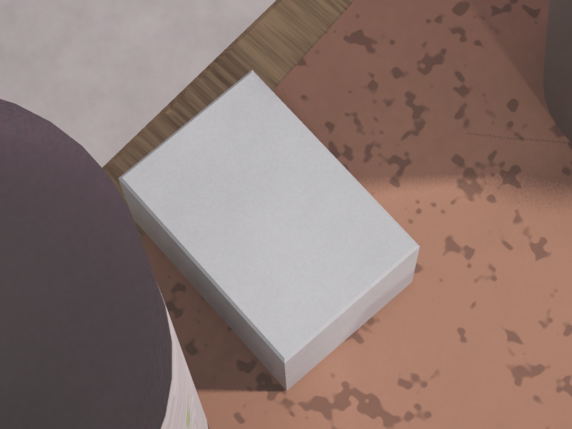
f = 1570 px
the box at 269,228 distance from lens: 40.1 cm
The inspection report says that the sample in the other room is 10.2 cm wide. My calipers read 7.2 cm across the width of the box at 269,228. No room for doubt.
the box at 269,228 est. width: 7.2 cm
